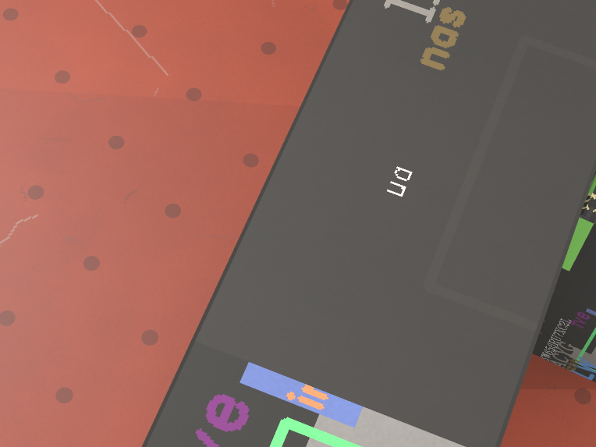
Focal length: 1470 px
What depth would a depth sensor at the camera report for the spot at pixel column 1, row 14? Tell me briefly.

I'd estimate 47.2 cm.

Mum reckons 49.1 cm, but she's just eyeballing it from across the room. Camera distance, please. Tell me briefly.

It's roughly 47.2 cm from the lens.

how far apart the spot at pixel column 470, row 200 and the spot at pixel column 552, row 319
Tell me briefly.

Approximately 14.5 cm.

